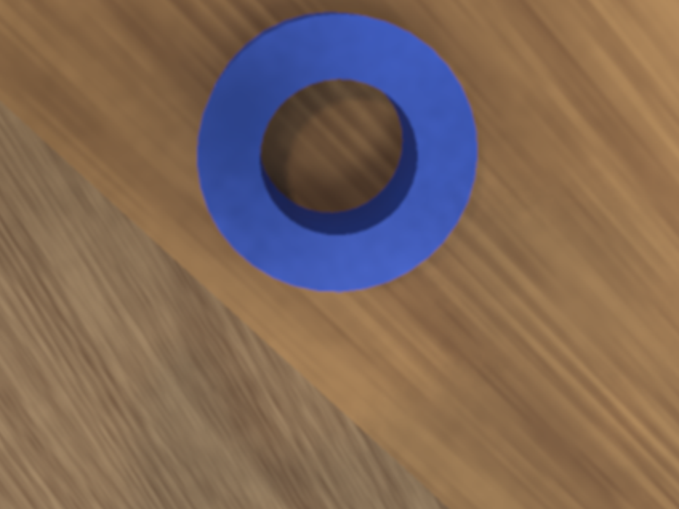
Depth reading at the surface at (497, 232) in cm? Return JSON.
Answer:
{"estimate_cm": 19.7}
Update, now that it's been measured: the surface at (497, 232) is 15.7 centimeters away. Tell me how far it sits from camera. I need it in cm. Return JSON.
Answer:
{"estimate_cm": 15.7}
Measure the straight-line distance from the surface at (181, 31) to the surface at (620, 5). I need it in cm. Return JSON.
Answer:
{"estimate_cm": 7.6}
